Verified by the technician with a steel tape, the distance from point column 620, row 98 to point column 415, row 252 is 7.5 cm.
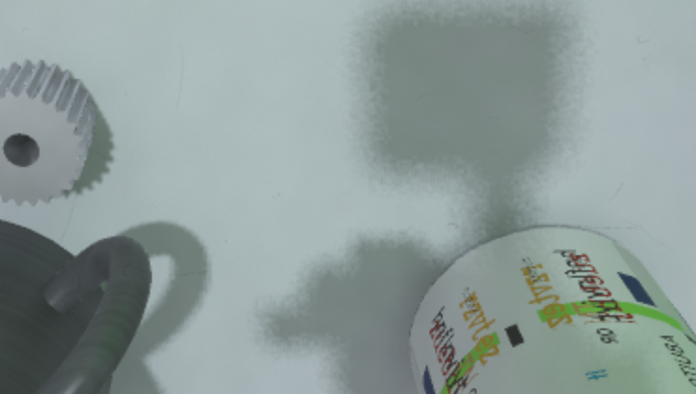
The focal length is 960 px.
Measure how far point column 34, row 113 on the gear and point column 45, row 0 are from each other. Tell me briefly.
Straight line: 3.4 cm.
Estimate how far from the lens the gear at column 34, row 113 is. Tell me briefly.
24.5 cm from the camera.
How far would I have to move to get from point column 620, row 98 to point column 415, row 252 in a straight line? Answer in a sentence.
It's 7.5 cm.
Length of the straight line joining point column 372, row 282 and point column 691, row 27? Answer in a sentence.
It comes to 11.8 cm.
